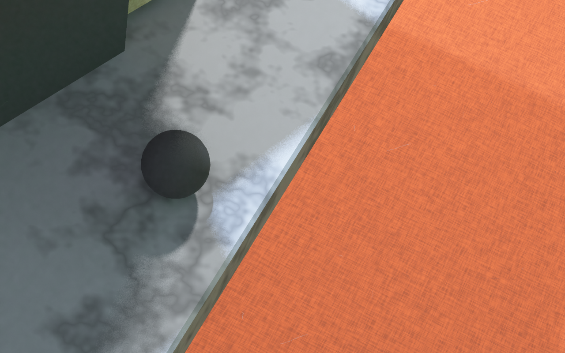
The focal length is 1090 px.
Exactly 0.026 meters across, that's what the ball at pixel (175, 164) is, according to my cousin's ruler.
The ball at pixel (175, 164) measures 0.026 meters across.
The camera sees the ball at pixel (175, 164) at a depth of 0.41 meters.
